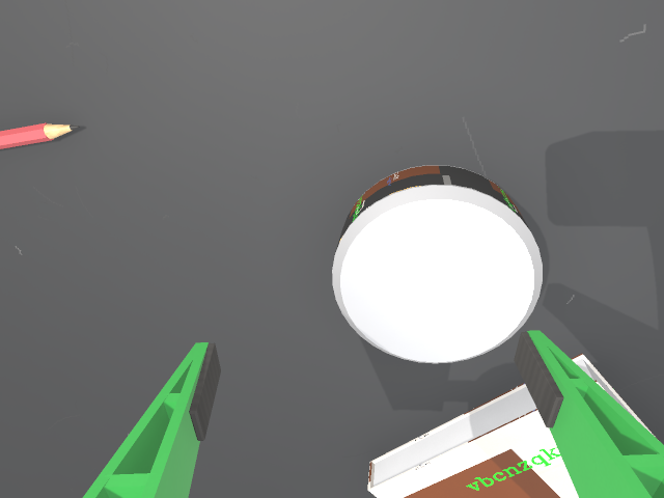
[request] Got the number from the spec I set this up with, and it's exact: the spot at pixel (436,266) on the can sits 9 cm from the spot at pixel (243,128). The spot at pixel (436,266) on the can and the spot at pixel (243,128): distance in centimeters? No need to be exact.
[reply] 9
